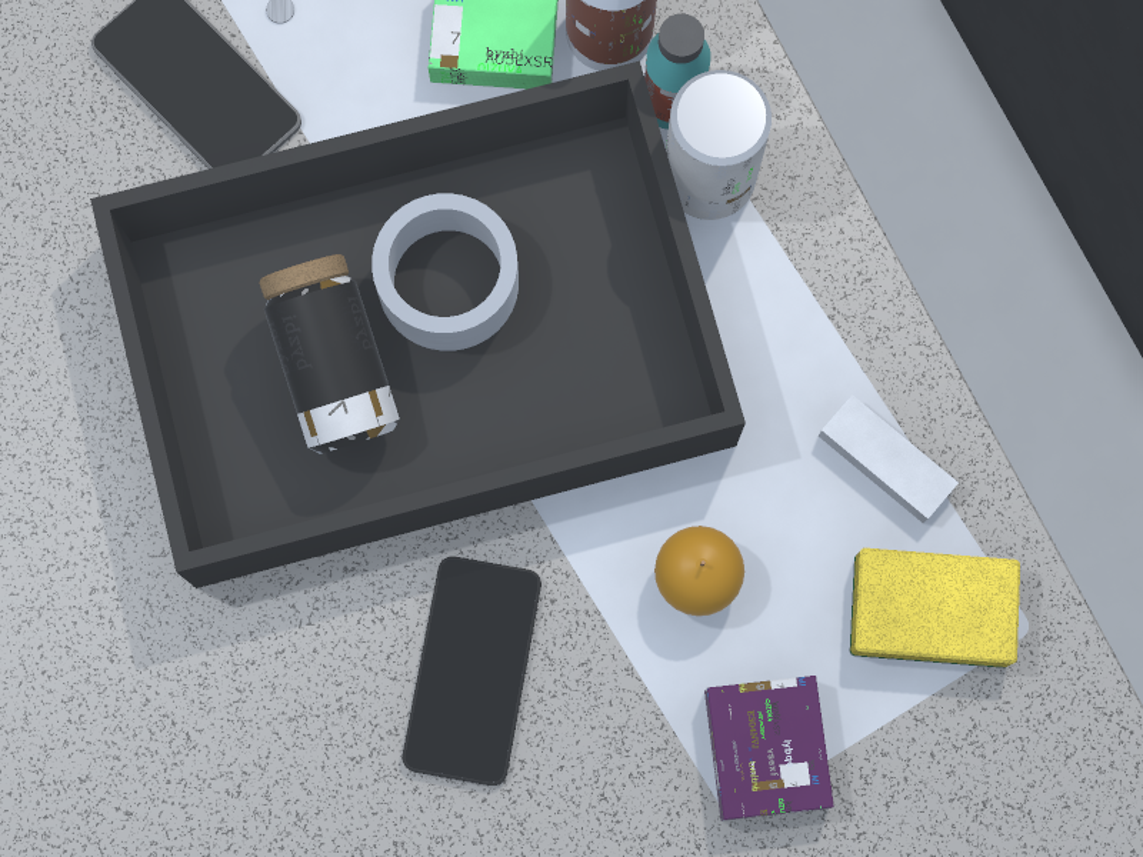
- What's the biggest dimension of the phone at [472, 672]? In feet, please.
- Probably 0.5 feet.
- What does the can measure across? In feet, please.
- roughly 0.2 feet
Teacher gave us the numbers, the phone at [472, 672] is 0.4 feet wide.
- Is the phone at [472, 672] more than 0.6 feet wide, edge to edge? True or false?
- false
